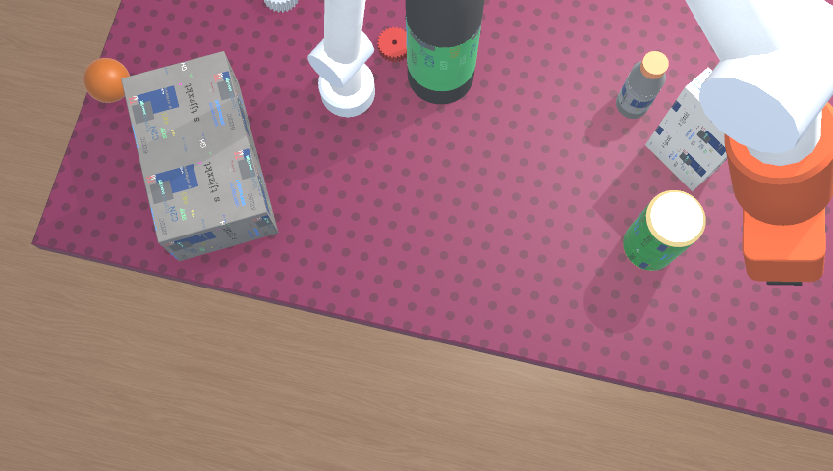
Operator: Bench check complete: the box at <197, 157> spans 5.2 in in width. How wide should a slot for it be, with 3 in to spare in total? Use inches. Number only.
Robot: 8.2
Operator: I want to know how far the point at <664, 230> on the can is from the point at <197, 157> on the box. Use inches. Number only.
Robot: 21.2
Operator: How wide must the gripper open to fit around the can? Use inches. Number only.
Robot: 2.4
